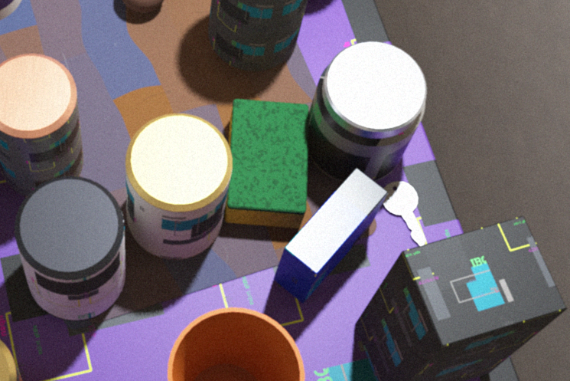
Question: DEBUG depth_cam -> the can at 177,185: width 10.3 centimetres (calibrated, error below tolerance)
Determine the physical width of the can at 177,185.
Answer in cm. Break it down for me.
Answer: True size: about 10.3 cm (given)
No estimate is needed, so the answer is 10.3 cm.
